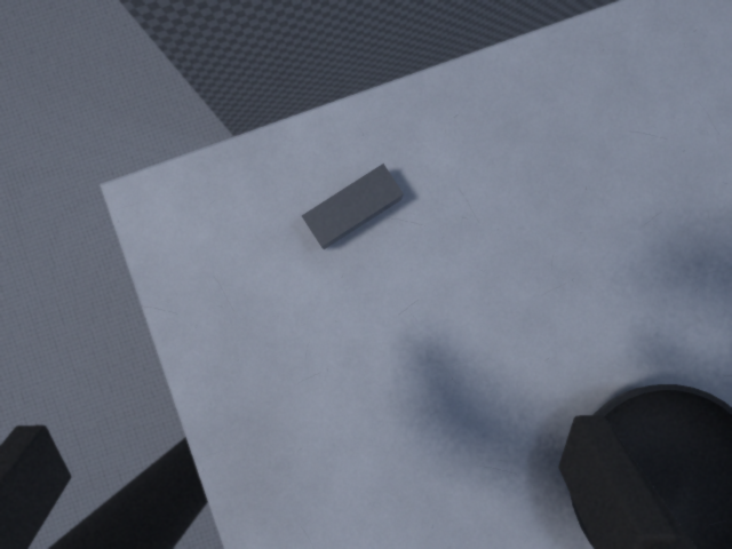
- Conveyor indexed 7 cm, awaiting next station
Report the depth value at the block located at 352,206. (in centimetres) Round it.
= 25
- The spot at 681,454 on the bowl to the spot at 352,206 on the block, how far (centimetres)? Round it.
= 23
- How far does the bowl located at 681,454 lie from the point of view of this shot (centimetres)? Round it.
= 26
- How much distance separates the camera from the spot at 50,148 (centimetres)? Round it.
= 96
